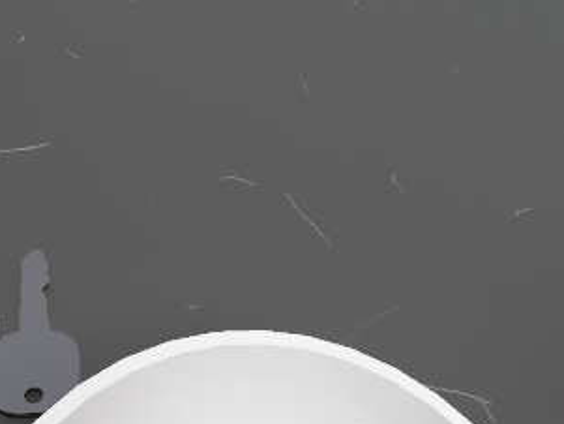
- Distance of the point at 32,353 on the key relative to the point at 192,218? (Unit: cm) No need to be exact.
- approximately 6 centimetres
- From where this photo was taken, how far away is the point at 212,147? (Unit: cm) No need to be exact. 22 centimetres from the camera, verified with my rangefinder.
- 22 centimetres
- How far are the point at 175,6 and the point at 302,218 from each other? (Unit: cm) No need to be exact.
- approximately 11 centimetres
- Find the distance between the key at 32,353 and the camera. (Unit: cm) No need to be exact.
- approximately 16 centimetres
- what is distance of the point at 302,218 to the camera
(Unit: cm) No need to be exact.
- approximately 21 centimetres
